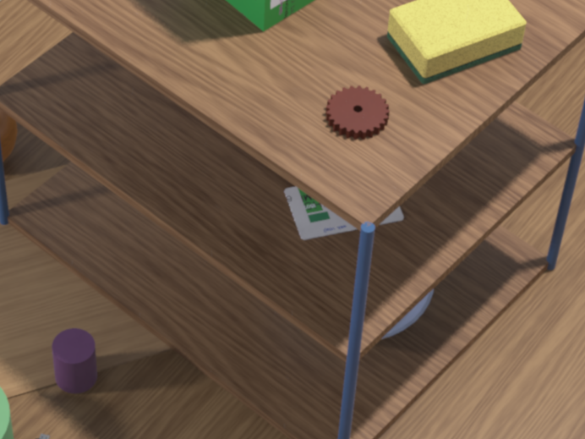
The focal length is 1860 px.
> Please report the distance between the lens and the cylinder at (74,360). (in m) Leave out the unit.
1.55
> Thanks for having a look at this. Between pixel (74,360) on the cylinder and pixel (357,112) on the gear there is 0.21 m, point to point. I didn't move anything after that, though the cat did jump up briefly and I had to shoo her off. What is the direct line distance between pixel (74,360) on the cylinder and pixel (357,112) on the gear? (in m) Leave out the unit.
0.21
